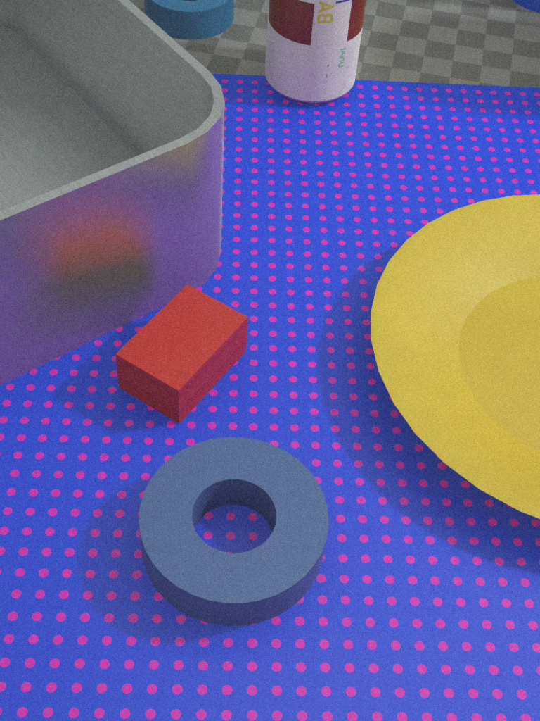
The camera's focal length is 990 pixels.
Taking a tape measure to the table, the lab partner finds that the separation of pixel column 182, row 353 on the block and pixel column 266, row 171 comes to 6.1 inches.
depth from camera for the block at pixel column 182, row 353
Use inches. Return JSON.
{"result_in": 16.7}
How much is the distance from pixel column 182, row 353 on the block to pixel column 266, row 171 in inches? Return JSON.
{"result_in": 6.1}
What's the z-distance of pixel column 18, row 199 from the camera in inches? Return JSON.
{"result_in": 20}
